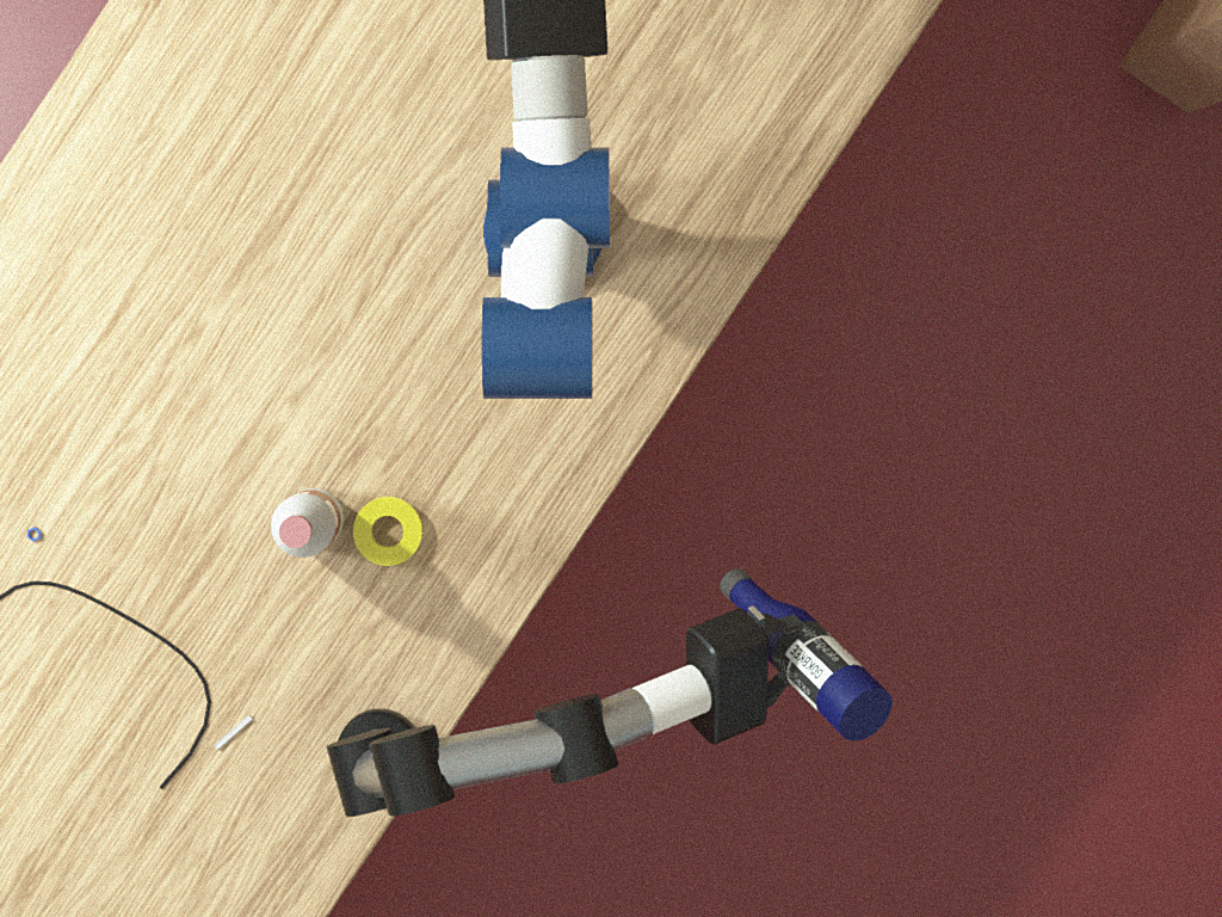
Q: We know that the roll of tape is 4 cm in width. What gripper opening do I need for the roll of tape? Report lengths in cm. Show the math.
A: Physical size = 4.0 cm, as given
Answer: 4.0 cm
